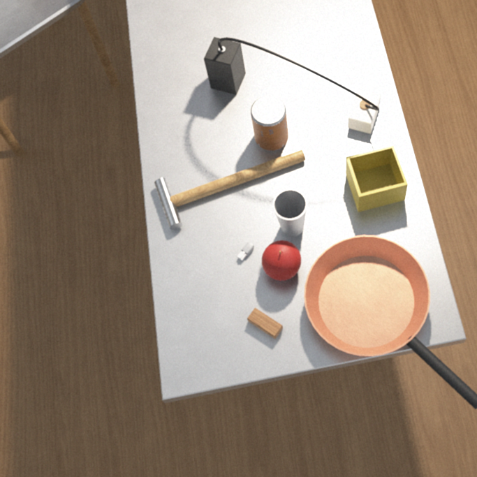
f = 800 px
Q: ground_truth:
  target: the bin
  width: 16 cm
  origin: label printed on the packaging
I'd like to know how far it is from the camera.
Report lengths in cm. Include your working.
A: Physical span ≈ 16.0 cm (as stated)
Opposite edges: (349, 185), (403, 171)
Span in pixels = √((403 - 349)² + (185 - 171)²) = 56 px
Depth = focal length × physical span / span in pixels = 800 × 16.0 / 56 = 228.6 cm
